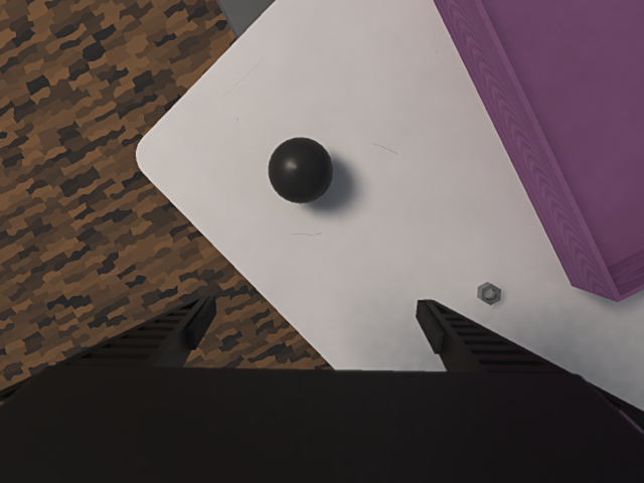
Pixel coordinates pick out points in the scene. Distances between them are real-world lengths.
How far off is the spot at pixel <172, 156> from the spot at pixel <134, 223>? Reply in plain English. It comes to 884 millimeters.
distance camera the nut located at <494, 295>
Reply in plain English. Its depth is about 238 millimeters.
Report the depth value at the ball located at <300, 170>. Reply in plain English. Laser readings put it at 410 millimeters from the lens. That's 410 millimeters.
